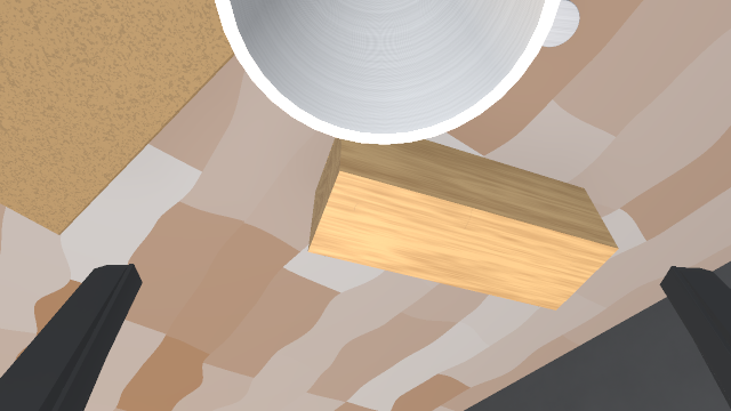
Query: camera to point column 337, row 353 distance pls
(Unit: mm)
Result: About 364 millimetres.
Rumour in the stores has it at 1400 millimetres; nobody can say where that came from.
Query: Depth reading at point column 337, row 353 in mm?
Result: About 364 millimetres.
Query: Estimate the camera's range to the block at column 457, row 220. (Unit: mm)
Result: About 209 millimetres.
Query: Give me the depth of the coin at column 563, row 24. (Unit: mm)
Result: About 196 millimetres.
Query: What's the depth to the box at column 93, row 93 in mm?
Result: About 164 millimetres.
